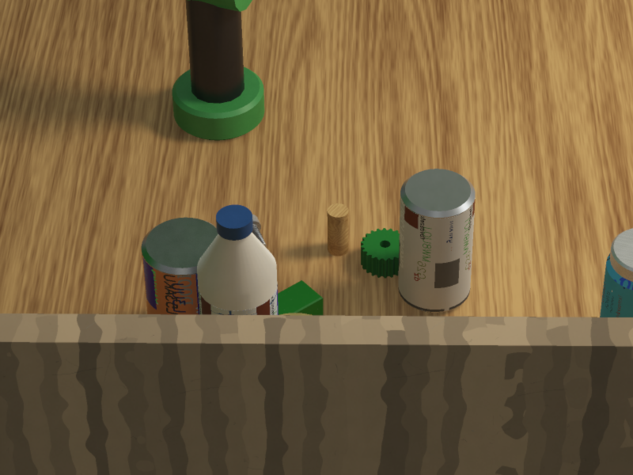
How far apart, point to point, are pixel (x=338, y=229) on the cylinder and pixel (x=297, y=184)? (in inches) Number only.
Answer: 4.6
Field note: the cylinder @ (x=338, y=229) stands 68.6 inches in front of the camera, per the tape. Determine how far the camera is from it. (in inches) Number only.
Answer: 68.6
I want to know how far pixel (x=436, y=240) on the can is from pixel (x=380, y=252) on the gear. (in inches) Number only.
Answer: 3.8
